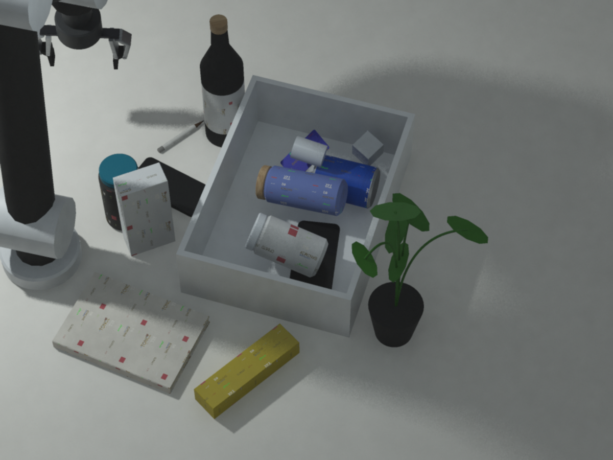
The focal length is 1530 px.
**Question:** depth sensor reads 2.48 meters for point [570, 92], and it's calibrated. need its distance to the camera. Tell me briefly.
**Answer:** In camera coordinates, point [570, 92] has a depth of 2.48 meters.

